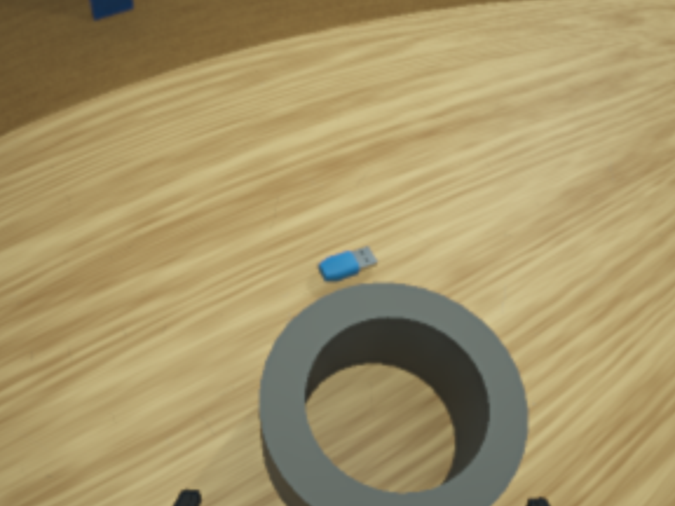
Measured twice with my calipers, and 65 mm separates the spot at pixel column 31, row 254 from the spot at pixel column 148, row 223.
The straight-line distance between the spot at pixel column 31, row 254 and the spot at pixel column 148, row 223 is 65 mm.
